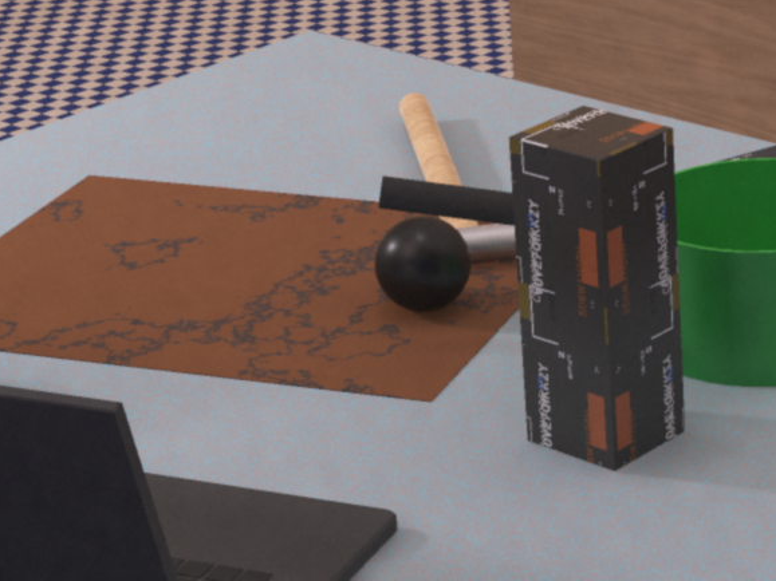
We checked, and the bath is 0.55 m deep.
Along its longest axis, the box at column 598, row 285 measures 0.22 m.
